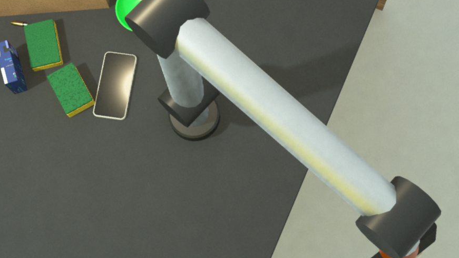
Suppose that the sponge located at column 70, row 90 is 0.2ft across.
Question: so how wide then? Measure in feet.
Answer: 0.2

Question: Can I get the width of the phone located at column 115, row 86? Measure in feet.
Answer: 0.2

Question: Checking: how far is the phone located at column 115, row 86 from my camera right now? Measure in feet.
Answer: 5.2

